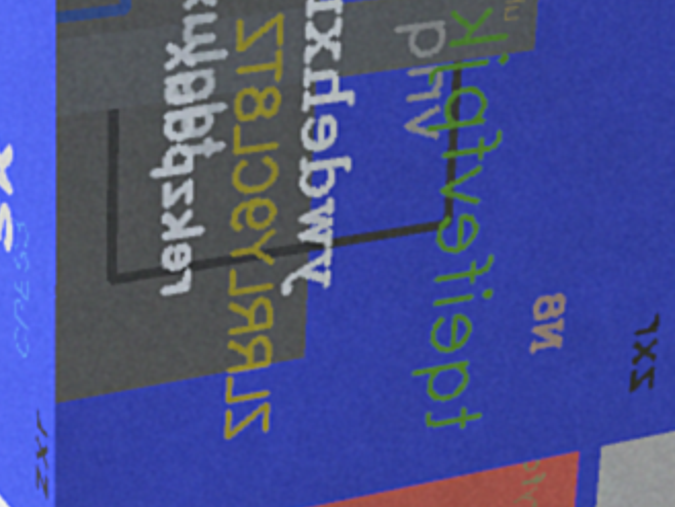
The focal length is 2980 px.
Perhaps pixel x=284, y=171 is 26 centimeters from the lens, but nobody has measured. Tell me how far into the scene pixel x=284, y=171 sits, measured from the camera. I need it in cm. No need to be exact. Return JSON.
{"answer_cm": 31}
